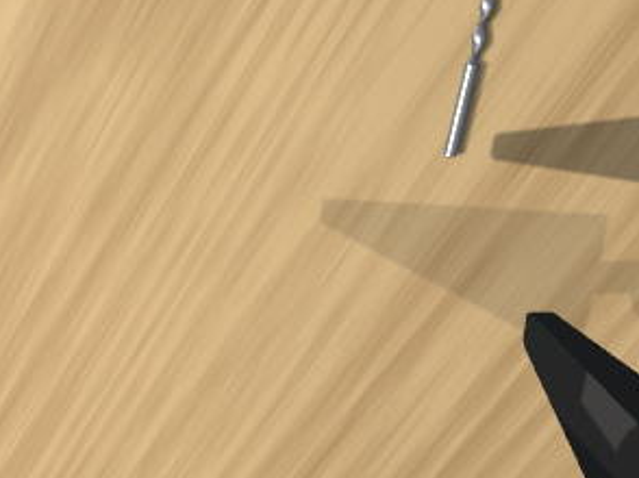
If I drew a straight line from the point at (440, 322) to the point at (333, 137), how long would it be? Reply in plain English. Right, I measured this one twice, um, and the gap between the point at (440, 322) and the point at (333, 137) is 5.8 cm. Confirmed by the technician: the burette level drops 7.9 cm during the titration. The answer is 5.8 cm.
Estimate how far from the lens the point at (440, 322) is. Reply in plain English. It's 20.9 cm away.
